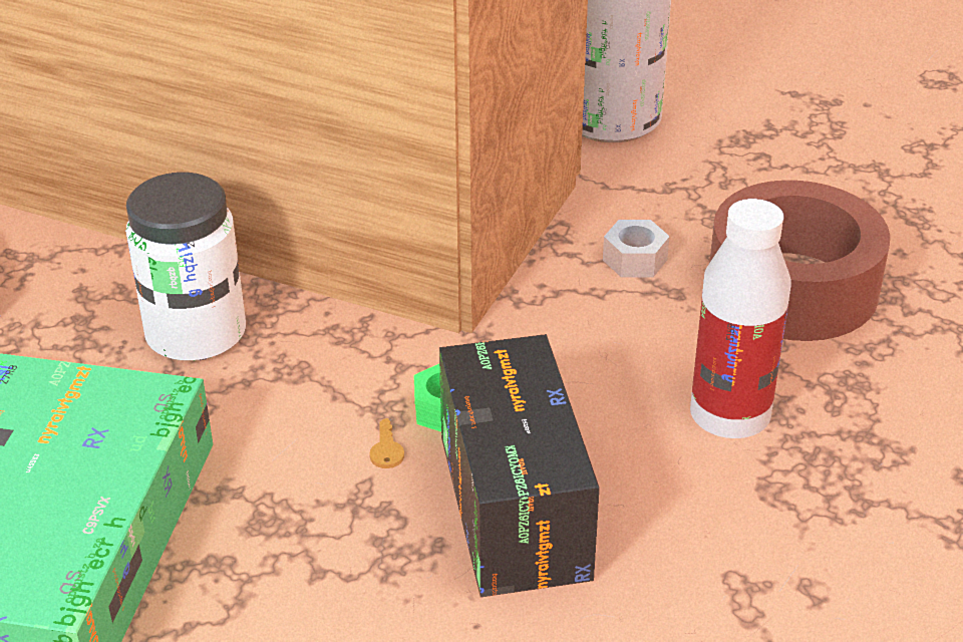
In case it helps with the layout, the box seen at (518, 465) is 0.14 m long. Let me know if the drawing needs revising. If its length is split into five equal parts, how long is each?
It works out to 0.028 m.
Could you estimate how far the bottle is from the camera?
The bottle has a depth from the camera of 0.866 m.
